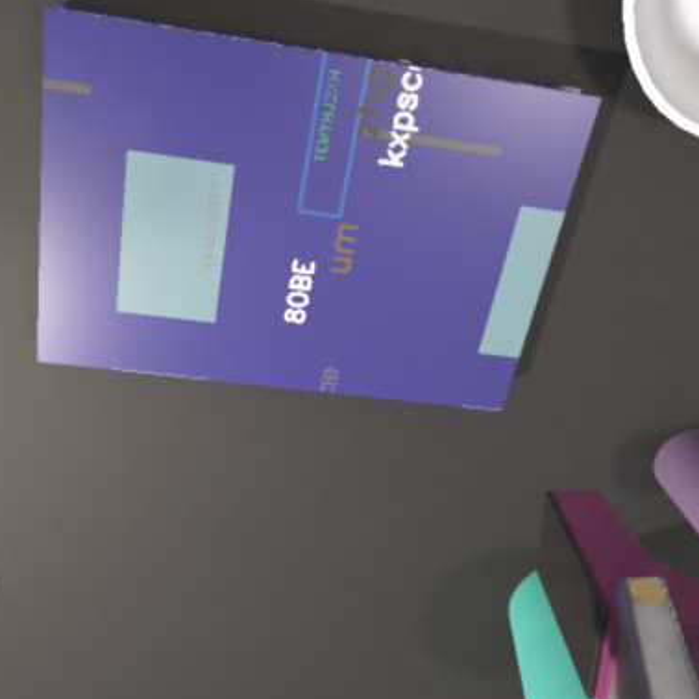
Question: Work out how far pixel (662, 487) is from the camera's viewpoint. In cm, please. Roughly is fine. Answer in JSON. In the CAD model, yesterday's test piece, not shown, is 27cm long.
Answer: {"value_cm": 40}

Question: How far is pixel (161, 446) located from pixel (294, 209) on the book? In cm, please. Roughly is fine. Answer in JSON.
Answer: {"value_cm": 13}

